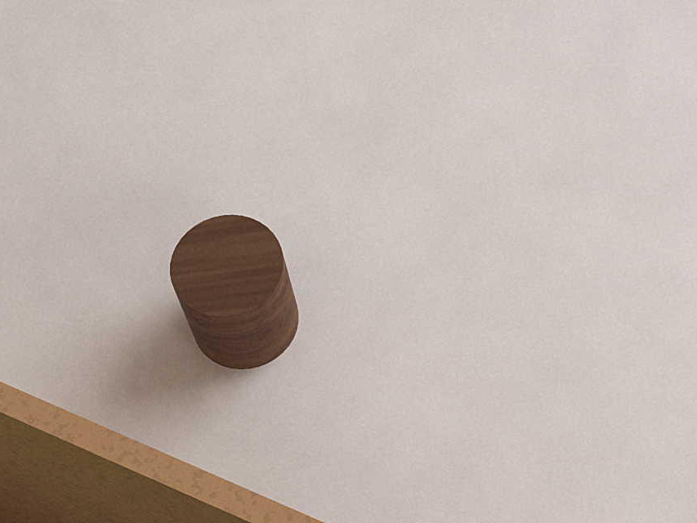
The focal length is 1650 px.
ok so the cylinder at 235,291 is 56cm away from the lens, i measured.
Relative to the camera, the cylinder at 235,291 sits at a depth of 56cm.
